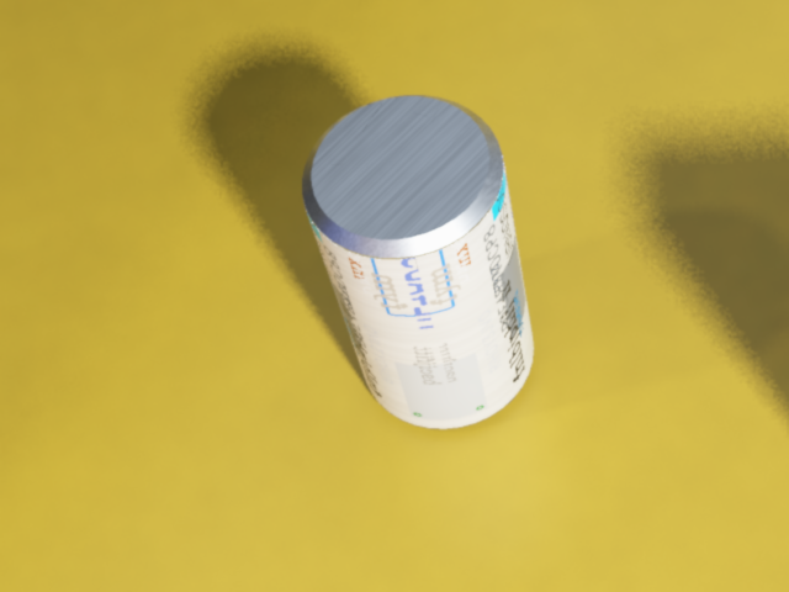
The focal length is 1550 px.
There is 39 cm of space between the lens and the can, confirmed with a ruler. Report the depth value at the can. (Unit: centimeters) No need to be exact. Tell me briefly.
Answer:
The camera is 39 cm from the can.
